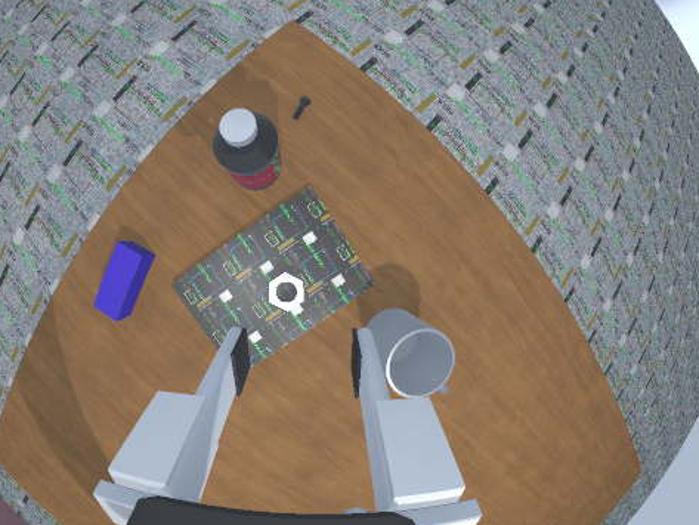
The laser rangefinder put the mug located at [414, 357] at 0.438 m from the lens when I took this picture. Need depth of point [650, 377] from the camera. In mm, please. 1649
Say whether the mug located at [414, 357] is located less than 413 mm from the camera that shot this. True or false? False
